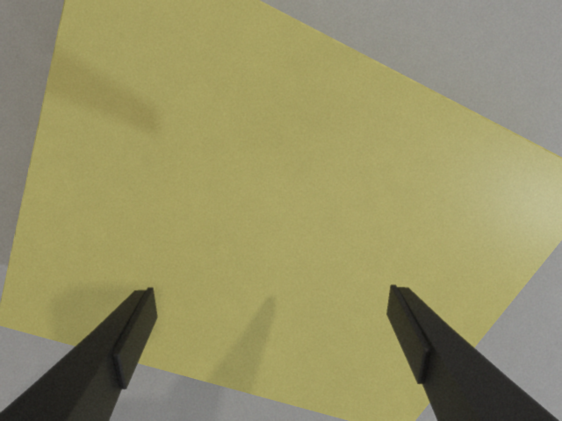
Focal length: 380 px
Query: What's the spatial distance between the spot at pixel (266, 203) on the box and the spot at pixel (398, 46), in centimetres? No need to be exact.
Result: 11 centimetres
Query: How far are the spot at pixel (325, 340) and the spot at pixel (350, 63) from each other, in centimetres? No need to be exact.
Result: 14 centimetres
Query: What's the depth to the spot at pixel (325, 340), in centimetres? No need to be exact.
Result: 21 centimetres
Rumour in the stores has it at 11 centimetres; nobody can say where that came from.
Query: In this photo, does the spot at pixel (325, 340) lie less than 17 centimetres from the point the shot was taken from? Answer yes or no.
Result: no
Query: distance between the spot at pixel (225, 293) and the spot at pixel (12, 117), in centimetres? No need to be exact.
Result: 15 centimetres
